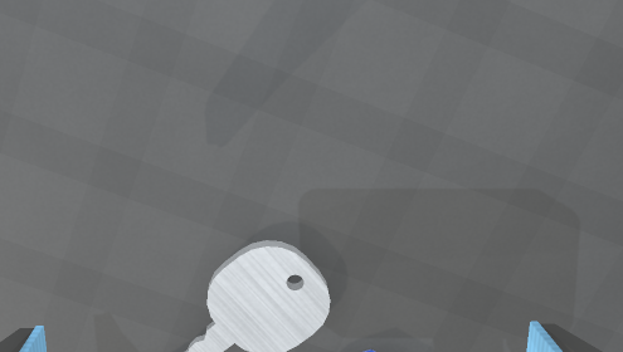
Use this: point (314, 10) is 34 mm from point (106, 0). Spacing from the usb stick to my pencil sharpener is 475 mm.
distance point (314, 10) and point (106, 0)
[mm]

34

